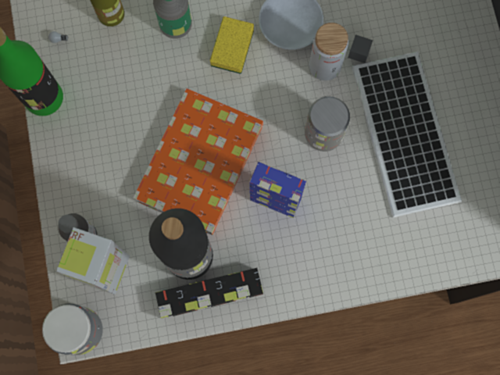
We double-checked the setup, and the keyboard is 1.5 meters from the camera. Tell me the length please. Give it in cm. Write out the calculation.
Depth = 150.0 cm (as stated)
Edge pixels: (386, 59), (427, 209)
Size in pixels = √((427 - 386)² + (209 - 59)²) = 156 px
Focal length ≈ 790 px
Real size = depth × size in pixels / focal length = 150.0 × 156 / 790 = 29.6 cm
